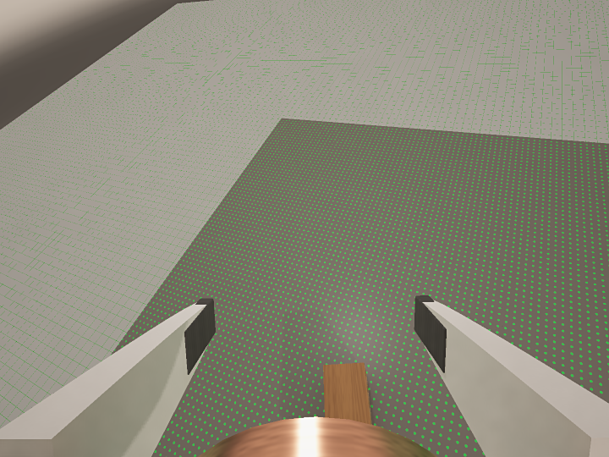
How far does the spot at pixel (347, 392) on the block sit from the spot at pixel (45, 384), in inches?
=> They're about 70.3 inches apart.
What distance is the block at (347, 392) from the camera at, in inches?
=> About 14.7 inches from the camera.
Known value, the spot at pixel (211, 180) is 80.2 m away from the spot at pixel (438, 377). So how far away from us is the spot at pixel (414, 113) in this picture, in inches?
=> It's 87.3 inches away.
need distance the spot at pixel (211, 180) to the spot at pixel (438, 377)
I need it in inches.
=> I think there's been a mix-up: it looks like 80.2 inches, not 80.2 m.
